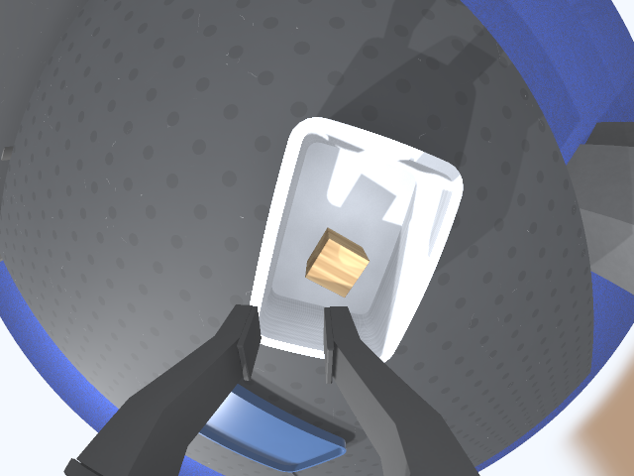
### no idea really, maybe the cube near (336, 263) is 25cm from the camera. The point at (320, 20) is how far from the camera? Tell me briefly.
Approximately 13.6cm.

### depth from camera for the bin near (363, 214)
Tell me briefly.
Around 17.2cm.

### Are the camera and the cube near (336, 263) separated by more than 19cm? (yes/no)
No

